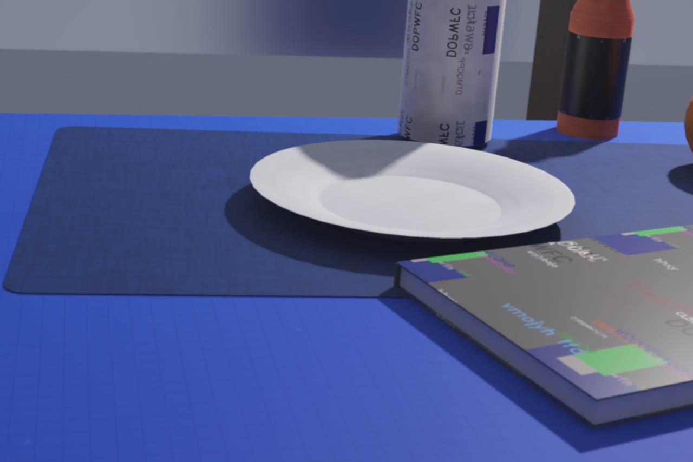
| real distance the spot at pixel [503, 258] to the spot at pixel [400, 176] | 17 cm |
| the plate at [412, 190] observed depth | 73 cm |
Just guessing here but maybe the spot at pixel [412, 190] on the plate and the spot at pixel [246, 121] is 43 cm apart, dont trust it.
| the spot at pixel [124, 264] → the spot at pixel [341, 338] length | 13 cm |
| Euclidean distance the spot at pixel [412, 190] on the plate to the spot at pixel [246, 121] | 19 cm |
